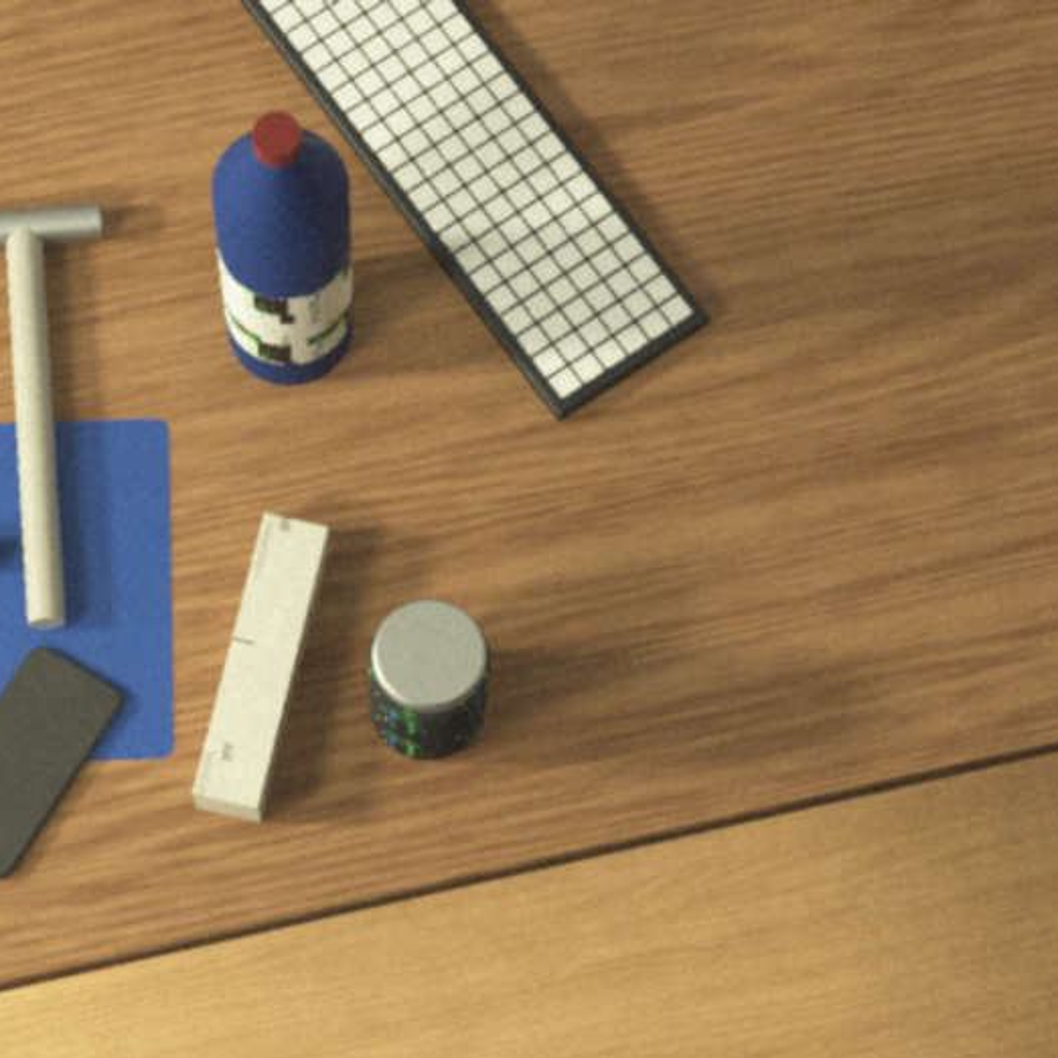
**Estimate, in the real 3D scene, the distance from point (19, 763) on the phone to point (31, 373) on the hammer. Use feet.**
0.9

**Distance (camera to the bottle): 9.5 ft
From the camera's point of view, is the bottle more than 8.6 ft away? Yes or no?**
Yes.

